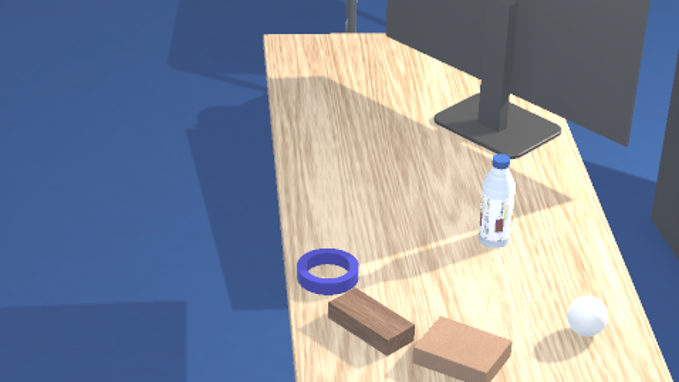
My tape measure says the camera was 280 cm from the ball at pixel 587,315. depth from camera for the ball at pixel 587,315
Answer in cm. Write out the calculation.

Depth ≈ 280.0 cm (given)
There's nothing to calculate: the depth is 280.0 cm.
